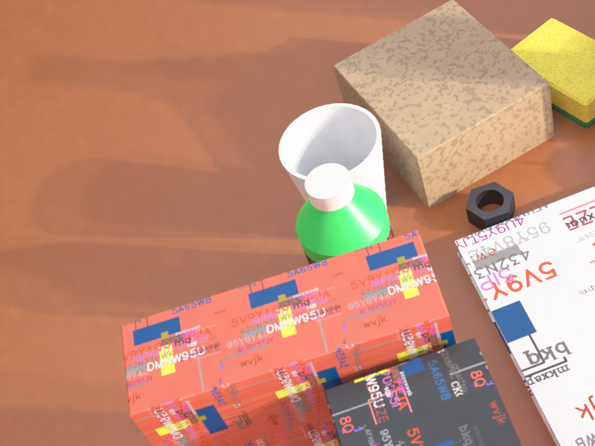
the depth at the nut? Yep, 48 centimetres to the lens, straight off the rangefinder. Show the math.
Depth ≈ 48.0 cm, as given
So the depth is 48.0 cm.
